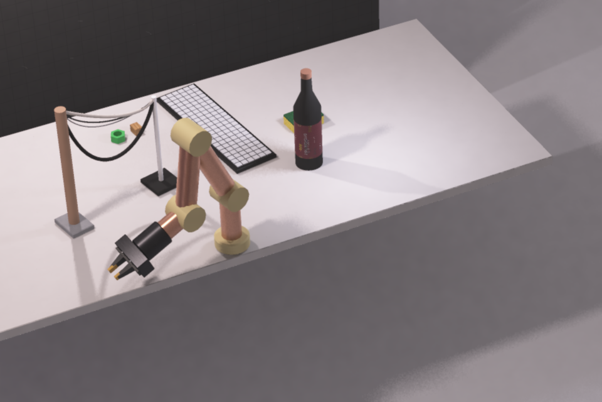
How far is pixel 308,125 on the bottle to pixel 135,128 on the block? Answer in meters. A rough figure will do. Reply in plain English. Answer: It comes to 0.5m.
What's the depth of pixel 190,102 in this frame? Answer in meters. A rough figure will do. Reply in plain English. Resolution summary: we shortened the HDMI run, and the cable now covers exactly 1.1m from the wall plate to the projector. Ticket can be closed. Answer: I'd say 5.7m.
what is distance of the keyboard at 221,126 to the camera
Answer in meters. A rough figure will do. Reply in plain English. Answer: I'd say 5.6m.
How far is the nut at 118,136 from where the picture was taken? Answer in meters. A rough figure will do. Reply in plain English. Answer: About 5.6m from the camera.
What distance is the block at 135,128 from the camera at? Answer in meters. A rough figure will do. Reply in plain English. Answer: Its depth is about 5.6m.
